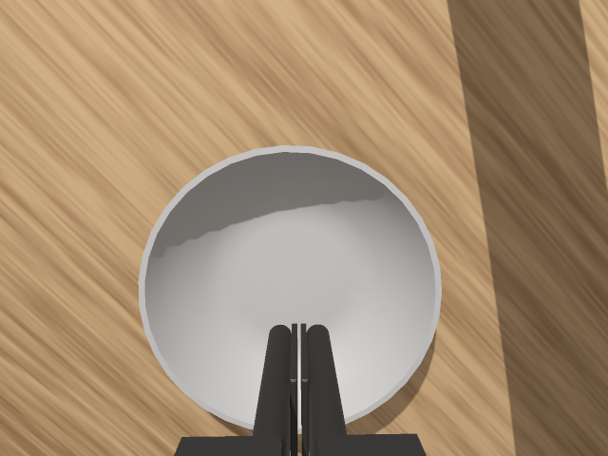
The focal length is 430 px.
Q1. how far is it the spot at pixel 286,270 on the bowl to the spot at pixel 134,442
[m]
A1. approximately 0.142 m

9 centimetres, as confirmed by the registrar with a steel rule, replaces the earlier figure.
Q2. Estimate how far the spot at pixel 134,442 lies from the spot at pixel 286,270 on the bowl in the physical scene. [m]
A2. 0.09 m

